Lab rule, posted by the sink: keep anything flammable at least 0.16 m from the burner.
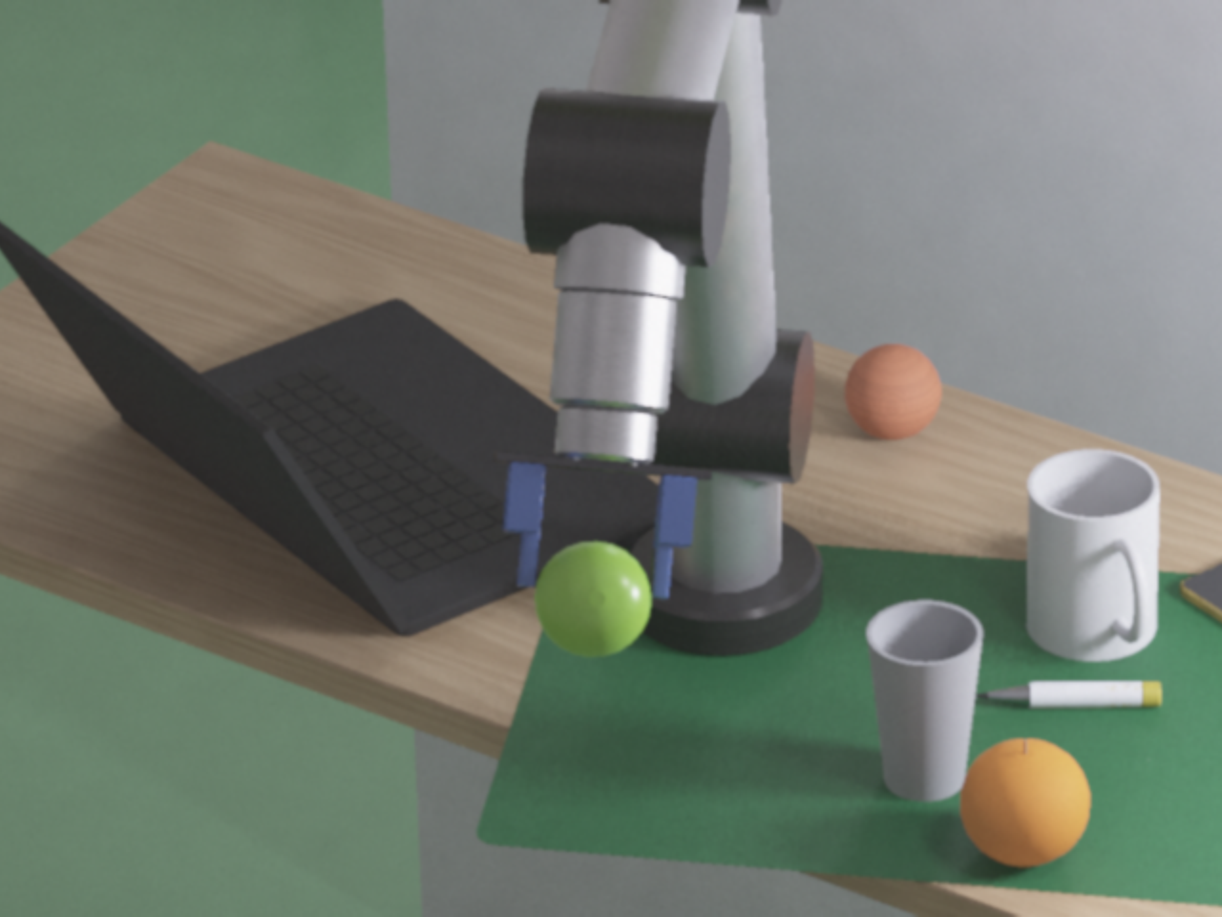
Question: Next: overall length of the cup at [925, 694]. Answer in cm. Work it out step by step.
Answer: Distance ≈ 483.0 cm
Endpoints: (924, 602), (924, 799)
Apparent size = 799 − 602 = 197 px
Focal length ≈ 7520 px
Physical size = distance × apparent size / focal length = 483.0 × 197 / 7520 = 12.7 cm
